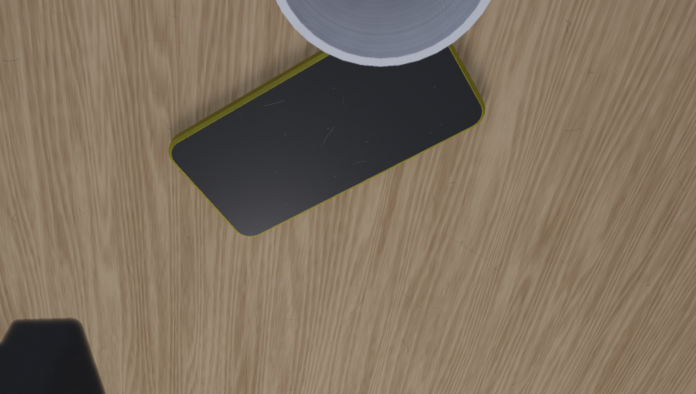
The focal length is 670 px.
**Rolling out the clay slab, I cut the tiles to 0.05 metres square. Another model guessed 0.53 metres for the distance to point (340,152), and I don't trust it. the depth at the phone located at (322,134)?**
0.35 metres

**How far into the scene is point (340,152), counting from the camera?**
0.36 metres

